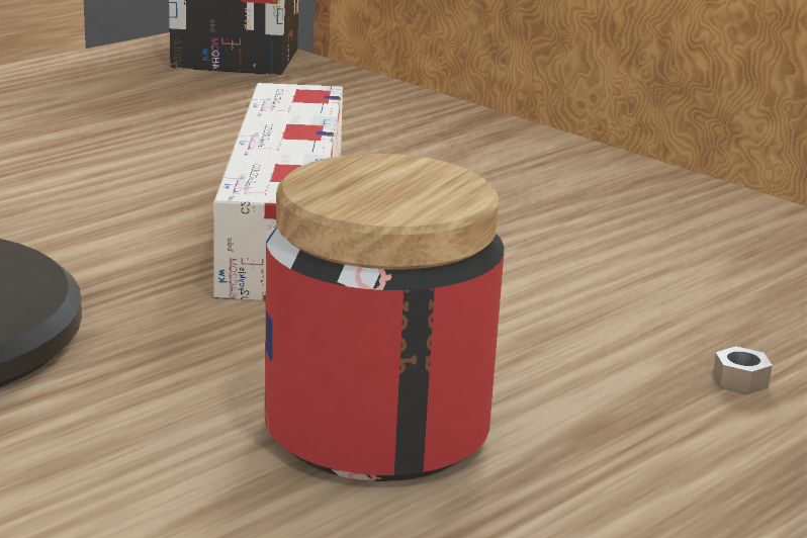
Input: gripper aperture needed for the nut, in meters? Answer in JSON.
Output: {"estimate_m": 0.021}
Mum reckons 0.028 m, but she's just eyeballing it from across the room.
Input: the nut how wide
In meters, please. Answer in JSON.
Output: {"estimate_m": 0.021}
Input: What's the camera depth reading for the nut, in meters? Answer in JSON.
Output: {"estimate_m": 0.591}
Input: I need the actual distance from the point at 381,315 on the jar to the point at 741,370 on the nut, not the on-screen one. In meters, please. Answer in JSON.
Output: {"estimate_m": 0.174}
